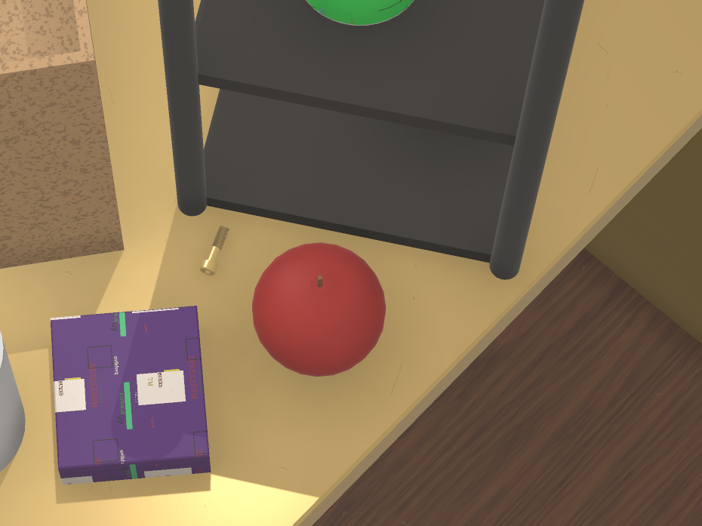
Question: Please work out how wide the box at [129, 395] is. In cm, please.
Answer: 7.9

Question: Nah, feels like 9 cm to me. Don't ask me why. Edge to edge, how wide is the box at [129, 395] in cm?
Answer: 7.9

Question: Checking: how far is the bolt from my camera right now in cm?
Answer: 124.6

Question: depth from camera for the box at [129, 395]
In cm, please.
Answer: 118.9

